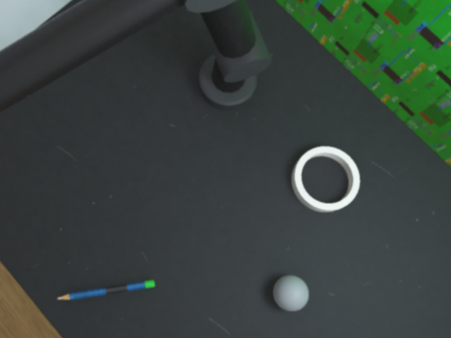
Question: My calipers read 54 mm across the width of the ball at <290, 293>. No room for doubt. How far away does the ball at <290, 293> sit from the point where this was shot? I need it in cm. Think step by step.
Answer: Actual size ~ 5.4 cm (as stated)
Edges: (273, 293), (308, 293)
Size in pixels = 308 - 273 = 35 px
Focal length ~ 610 px
Depth = focal length * actual size / size in pixels = 610 * 5.4 / 35 = 94.1 cm
